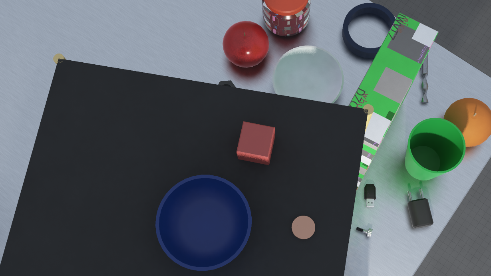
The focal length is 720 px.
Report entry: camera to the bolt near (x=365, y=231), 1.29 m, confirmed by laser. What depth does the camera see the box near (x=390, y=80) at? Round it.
About 1.03 m.
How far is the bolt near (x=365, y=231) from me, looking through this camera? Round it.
1.29 m.
